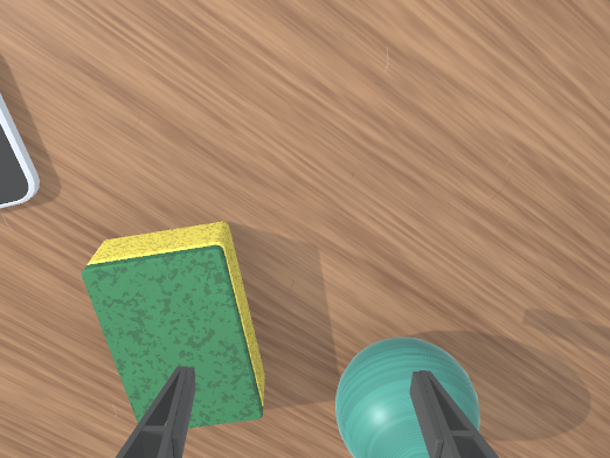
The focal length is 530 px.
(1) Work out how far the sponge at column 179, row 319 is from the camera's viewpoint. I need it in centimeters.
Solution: 23.2 centimeters
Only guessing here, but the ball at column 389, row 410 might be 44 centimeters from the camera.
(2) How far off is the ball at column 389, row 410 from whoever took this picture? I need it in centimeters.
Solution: 22.4 centimeters
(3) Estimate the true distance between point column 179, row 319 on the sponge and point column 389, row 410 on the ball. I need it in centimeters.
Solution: 9.9 centimeters
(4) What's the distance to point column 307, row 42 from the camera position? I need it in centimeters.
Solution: 21.4 centimeters
